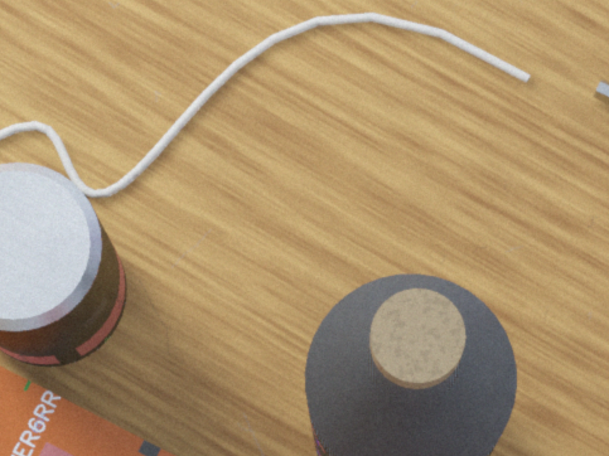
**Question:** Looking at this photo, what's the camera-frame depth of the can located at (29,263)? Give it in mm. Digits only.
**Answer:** 1022

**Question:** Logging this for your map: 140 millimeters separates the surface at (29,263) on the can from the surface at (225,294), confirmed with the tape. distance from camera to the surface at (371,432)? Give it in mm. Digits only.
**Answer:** 915

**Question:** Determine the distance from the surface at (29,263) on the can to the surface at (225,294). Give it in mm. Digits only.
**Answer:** 140

